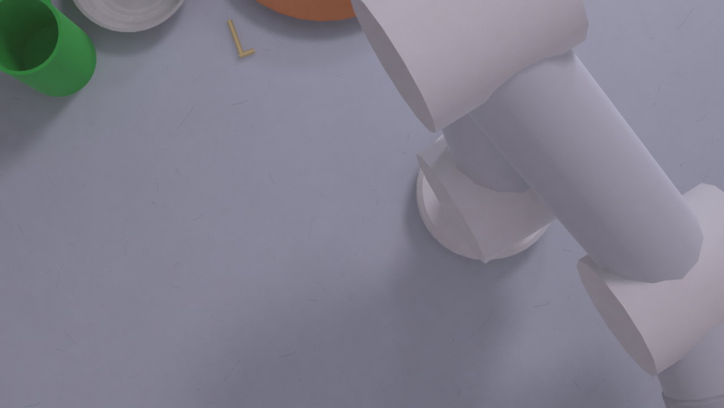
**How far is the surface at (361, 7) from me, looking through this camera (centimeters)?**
53 cm

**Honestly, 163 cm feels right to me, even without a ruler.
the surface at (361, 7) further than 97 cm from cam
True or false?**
false

